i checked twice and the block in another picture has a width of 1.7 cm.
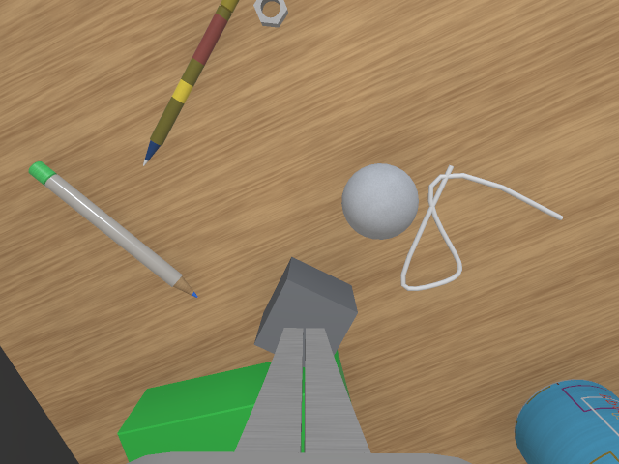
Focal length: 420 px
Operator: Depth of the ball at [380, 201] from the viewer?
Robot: 21.5 cm
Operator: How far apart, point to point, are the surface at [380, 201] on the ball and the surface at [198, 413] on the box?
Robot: 16.1 cm
